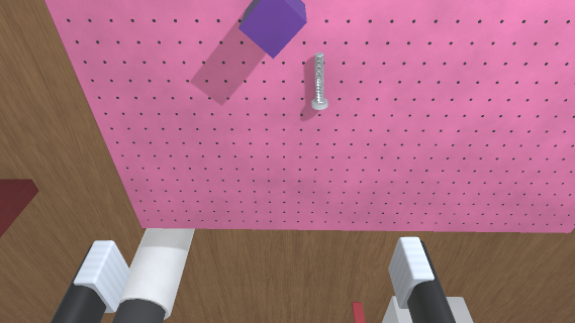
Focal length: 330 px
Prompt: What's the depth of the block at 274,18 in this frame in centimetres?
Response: 22.8

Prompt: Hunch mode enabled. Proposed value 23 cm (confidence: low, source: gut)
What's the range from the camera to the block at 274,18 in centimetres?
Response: 22.8

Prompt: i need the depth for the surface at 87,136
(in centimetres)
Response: 130.7

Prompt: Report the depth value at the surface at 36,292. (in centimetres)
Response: 205.7

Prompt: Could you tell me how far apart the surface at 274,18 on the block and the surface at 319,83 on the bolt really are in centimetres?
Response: 8.3

